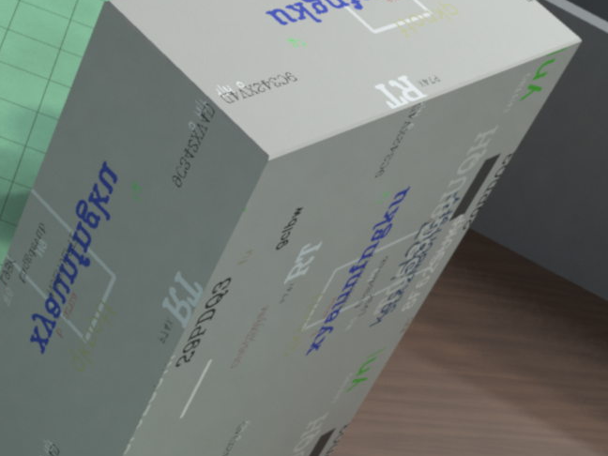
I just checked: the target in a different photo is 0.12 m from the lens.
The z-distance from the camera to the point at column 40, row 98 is 0.771 m.
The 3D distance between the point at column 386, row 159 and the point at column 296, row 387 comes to 0.115 m.
